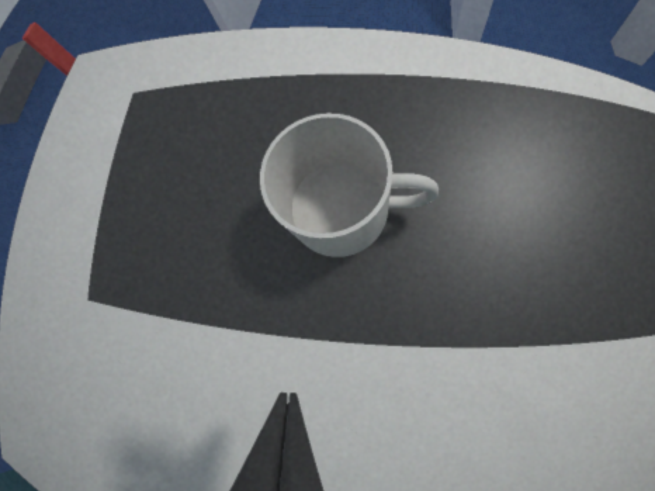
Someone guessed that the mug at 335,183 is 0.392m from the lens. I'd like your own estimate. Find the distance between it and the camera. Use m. Approx. 0.31m.
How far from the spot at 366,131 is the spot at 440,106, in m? Approx. 0.133m.
